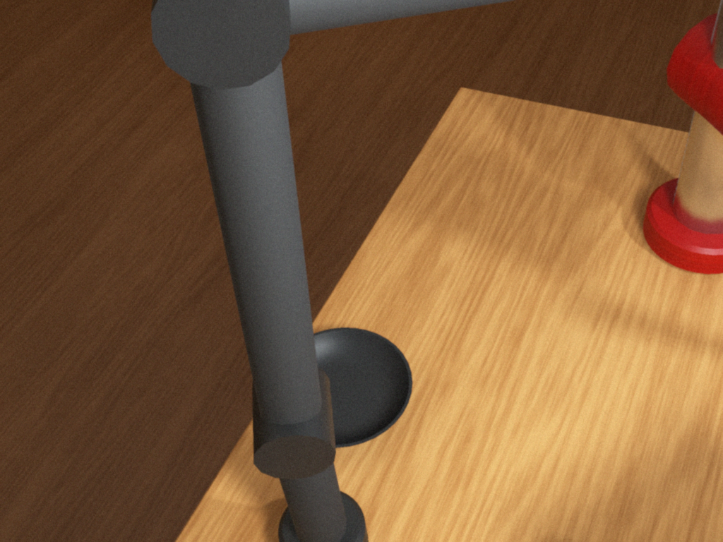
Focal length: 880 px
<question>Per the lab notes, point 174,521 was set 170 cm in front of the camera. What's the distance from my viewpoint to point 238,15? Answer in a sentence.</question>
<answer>The z-distance from the camera to point 238,15 is 33 cm.</answer>
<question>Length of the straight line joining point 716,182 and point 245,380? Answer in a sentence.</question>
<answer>The vector from point 716,182 to point 245,380 has a length of 127 cm.</answer>
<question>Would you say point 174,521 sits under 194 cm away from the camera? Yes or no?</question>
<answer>yes</answer>
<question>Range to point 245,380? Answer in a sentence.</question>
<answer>Along the camera's viewing axis, point 245,380 is 191 cm out.</answer>
